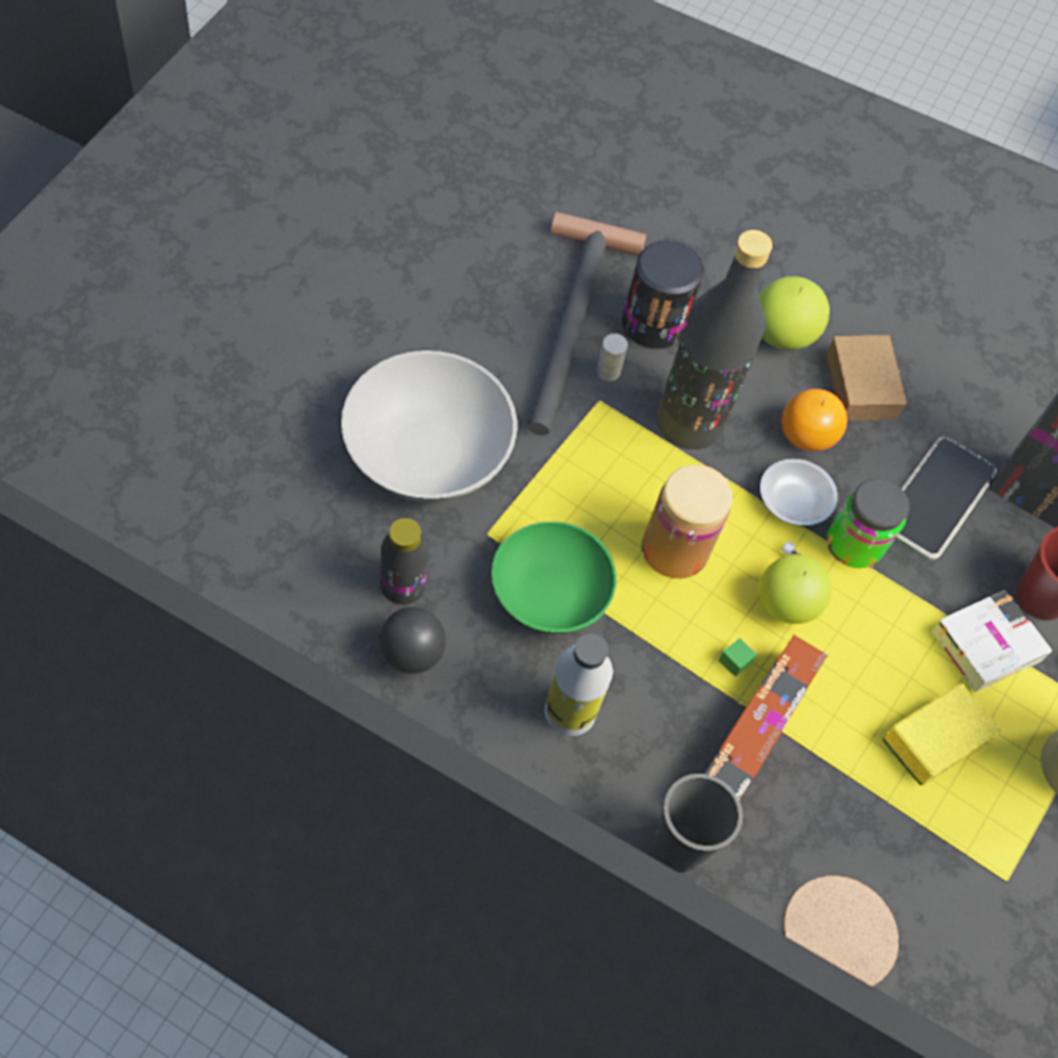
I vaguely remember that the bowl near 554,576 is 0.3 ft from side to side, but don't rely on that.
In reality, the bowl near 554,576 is 0.4 ft wide.
